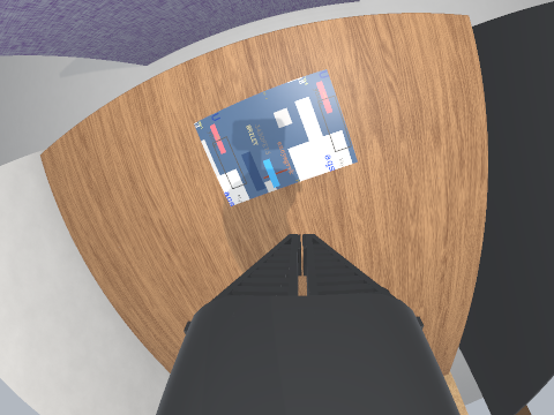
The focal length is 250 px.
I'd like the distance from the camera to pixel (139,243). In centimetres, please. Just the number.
53.5
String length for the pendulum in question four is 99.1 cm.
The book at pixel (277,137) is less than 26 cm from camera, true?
nope
